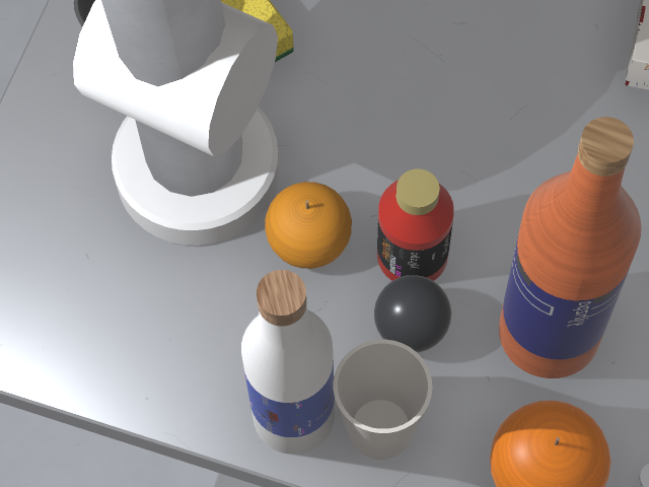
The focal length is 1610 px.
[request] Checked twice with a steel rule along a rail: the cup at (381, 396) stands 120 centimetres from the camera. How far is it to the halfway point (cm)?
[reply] 60
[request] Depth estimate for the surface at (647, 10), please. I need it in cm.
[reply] 130
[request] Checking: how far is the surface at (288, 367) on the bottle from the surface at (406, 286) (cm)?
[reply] 17
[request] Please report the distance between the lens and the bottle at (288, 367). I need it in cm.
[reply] 104.8
